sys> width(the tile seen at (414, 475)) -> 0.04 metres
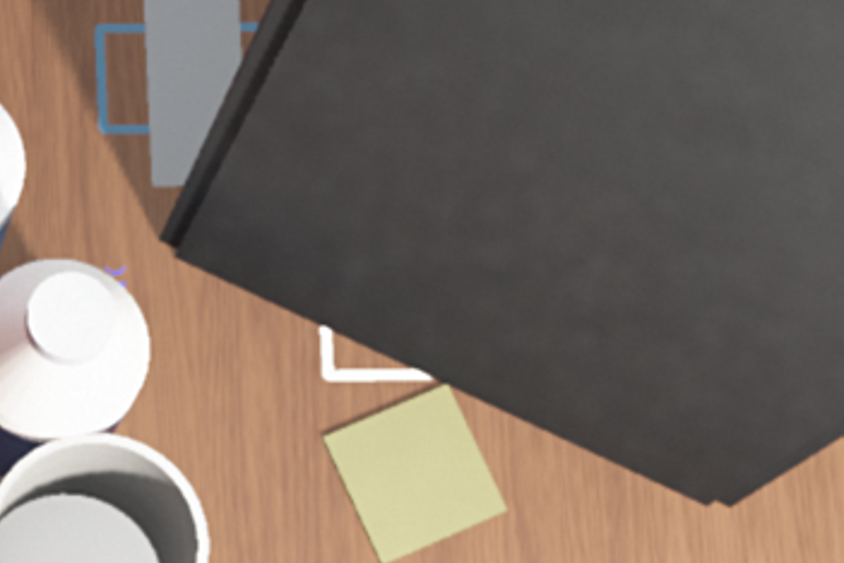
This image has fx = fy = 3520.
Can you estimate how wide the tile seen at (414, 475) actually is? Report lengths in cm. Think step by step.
Actual size = 4.0 cm, as given
No estimate is needed, so the answer is 4.0 cm.
